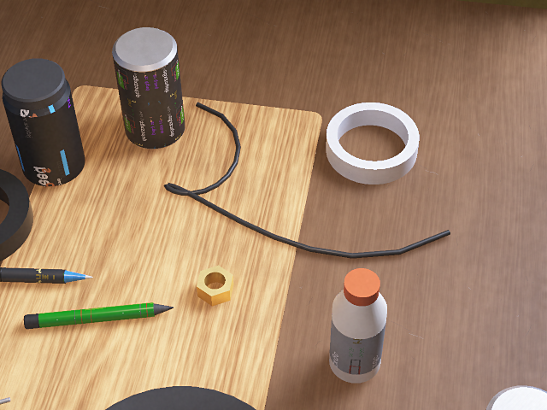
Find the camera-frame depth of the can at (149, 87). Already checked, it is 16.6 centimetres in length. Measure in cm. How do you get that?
Physical size: about 16.6 cm (given)
Opposite edges: (141, 27), (160, 148)
Size in pixels = sqrt((160 - 141)^2 + (148 - 27)^2) = 122 px
Focal length: about 1070 px
Distance from the camera = focal length * physical size / size in pixels = 1070 * 16.6 / 122 = 145.6 cm
